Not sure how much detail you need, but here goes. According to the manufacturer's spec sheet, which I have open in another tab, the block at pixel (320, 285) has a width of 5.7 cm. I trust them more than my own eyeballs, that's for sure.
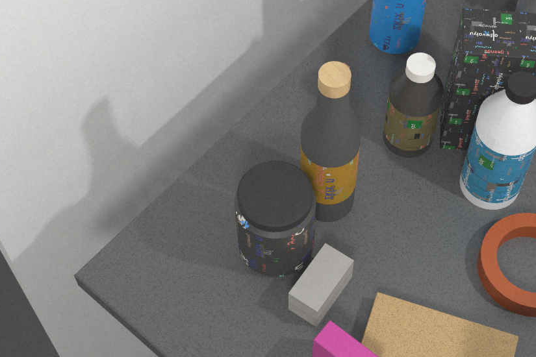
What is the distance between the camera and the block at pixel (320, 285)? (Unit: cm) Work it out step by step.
Real size = 5.7 cm (from the question)
Opposite edges: (304, 272), (337, 296)
Size in pixels = √((337 − 304)² + (296 − 272)²) = 41 px
Focal length ≈ 970 px
Distance from the camera = focal length × real size ÷ size in pixels = 970 × 5.7 ÷ 41 = 134.9 cm
